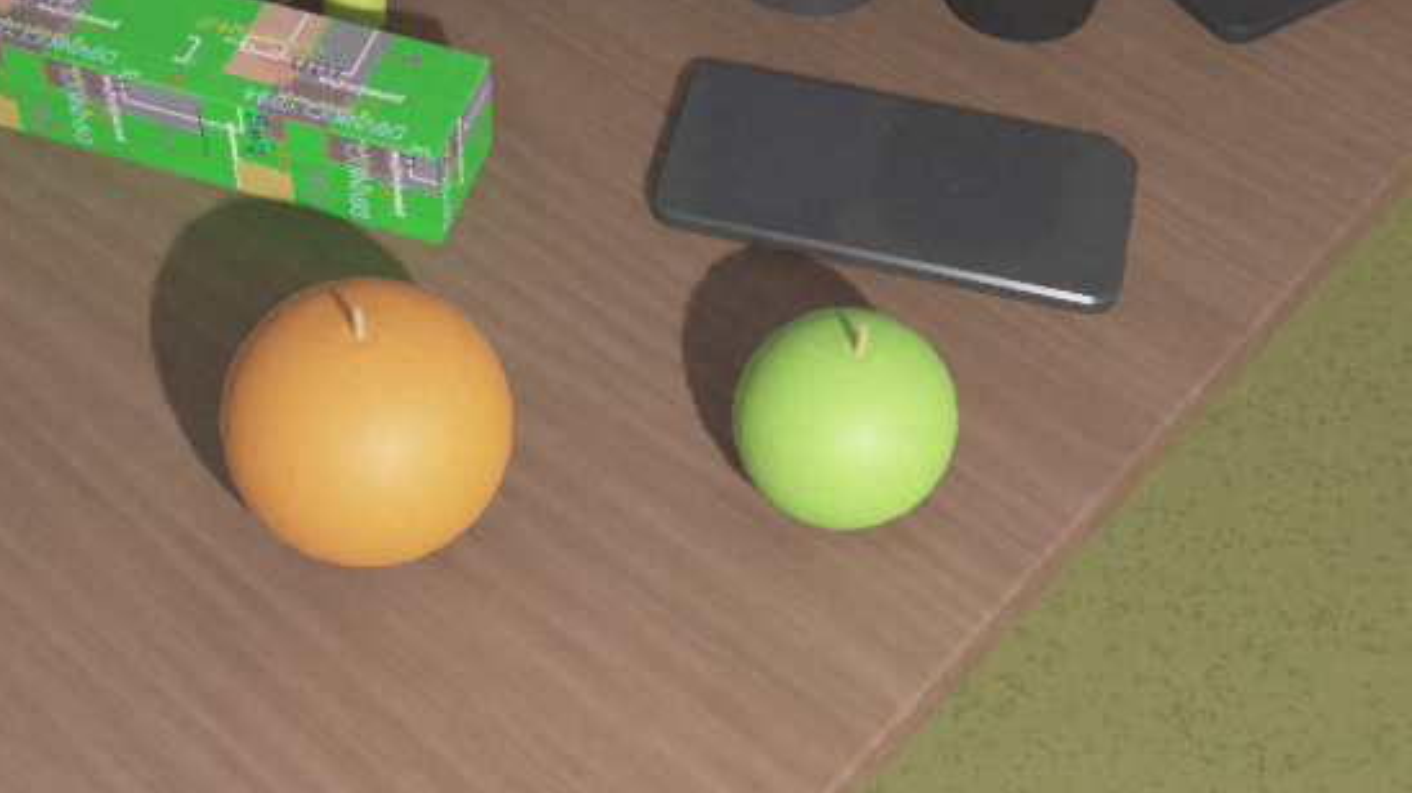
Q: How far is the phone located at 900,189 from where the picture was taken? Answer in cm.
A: 65.8 centimetres.
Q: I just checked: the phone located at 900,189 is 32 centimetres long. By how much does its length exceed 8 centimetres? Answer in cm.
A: 24 centimetres.
